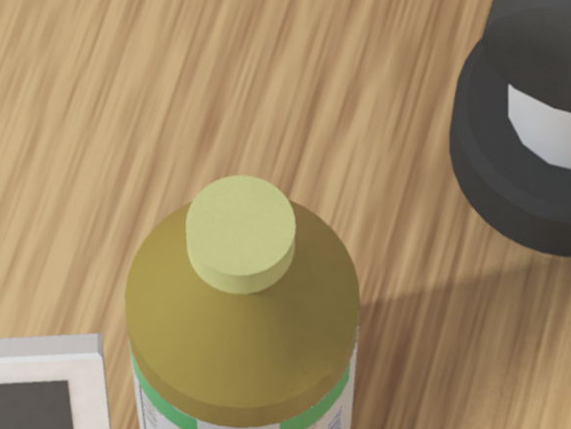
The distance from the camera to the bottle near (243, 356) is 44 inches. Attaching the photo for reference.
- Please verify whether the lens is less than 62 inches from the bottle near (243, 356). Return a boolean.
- True
